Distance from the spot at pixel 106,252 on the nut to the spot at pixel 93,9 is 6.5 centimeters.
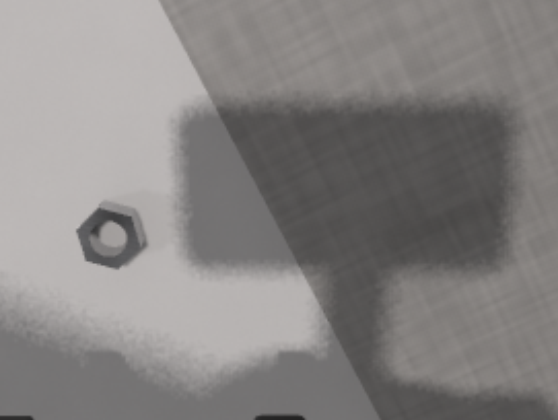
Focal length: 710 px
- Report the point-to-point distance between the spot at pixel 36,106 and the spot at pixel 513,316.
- I get 14.5 centimeters.
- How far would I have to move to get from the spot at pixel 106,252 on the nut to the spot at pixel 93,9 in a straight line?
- 6.5 centimeters, as you mentioned.
